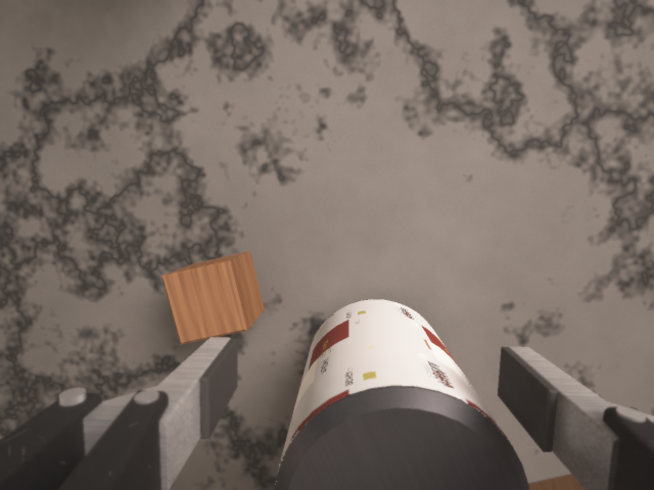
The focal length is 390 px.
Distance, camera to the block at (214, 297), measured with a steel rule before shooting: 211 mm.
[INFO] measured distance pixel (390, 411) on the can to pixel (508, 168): 179 mm
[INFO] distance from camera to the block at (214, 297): 211 mm
